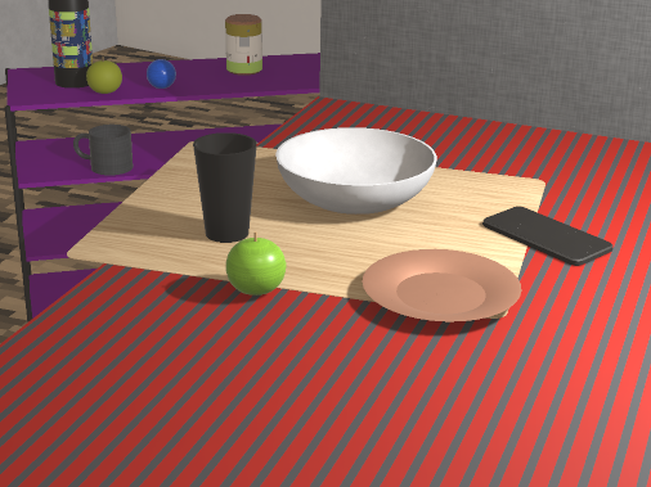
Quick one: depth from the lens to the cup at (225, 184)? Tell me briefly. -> The depth of the cup at (225, 184) is 1.32 metres.
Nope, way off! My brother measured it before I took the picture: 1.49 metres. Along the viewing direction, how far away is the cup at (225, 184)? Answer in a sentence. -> The z-distance from the camera to the cup at (225, 184) is 1.49 metres.
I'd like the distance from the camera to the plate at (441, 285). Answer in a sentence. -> The z-distance from the camera to the plate at (441, 285) is 1.42 metres.
